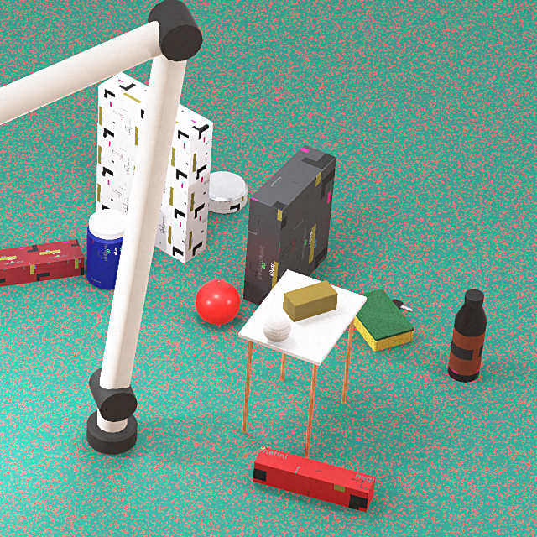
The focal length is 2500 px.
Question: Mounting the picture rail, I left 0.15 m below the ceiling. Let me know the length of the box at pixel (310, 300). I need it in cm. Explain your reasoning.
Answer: Depth ≈ 380.9 cm
Edge pixels: (283, 309), (336, 292)
Size in pixels = sqrt((336 - 283)^2 + (309 - 292)^2) = 56 px
Real size = depth * size in pixels / focal length = 380.9 * 56 / 2500 = 8.5 cm
